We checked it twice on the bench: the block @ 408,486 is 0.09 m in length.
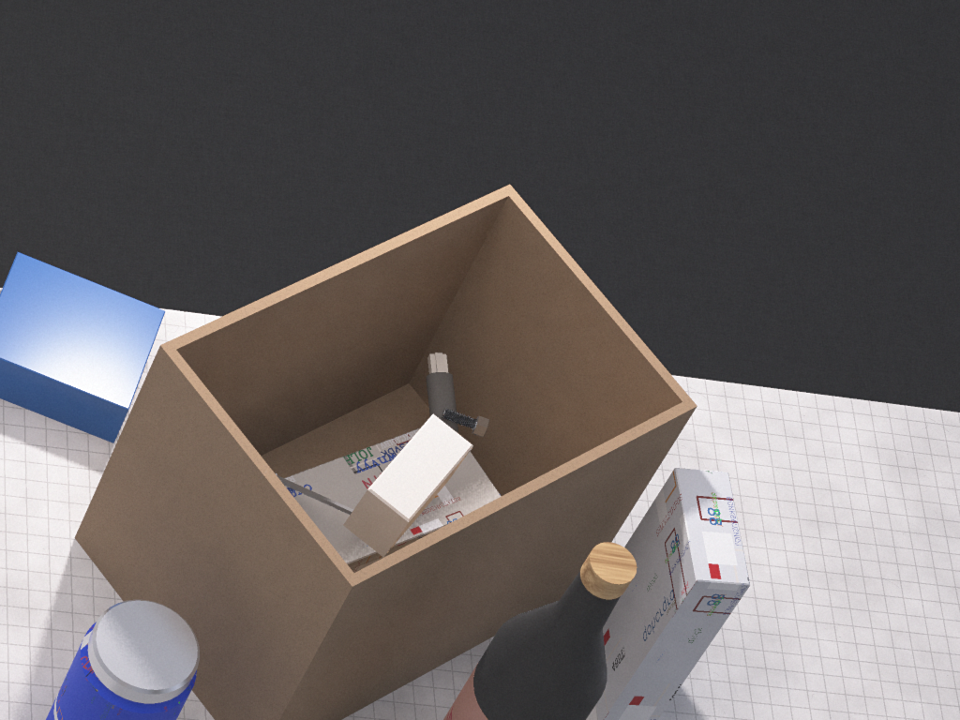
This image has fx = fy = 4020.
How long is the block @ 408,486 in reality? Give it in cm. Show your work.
Physical span: about 9.0 cm (your figure)
There's nothing to calculate: the length is 9.0 cm.
